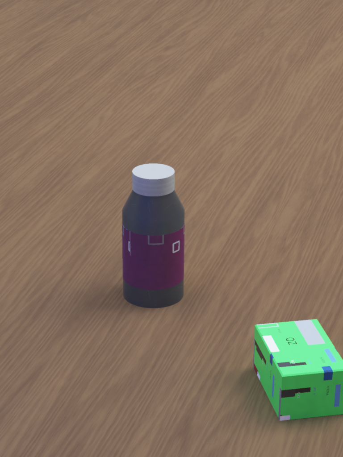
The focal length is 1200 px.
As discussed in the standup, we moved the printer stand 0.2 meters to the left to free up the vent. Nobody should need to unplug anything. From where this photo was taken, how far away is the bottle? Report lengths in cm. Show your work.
Actual size ≈ 10.5 cm
Edge pixels: (153, 163), (153, 308)
Apparent size = 308 − 163 = 145 px
Distance from the camera = focal length × actual size ÷ apparent size = 1200 × 10.5 ÷ 145 = 86.9 cm
